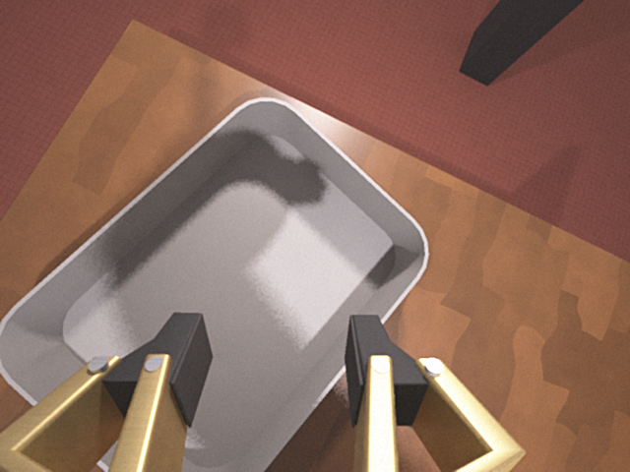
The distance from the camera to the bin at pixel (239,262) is 31.5 cm.
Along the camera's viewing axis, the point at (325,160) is 30.8 cm out.
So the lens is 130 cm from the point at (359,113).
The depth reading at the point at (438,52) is 139.7 cm.
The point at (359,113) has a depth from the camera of 130 cm.
